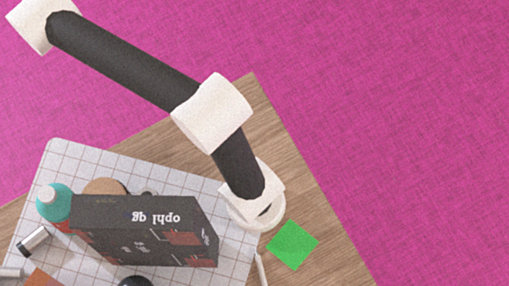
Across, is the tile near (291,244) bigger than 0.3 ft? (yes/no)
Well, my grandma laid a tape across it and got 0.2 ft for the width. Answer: no
